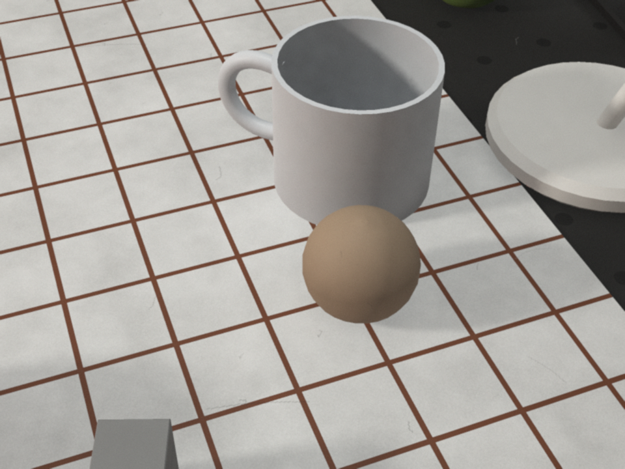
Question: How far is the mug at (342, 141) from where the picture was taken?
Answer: 45.2 centimetres.

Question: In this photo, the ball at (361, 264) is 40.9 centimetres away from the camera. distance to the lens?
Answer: 40.9 centimetres.

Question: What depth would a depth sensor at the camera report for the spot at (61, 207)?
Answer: 50.5 centimetres.

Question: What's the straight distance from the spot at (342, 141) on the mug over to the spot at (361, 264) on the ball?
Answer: 7.4 centimetres.

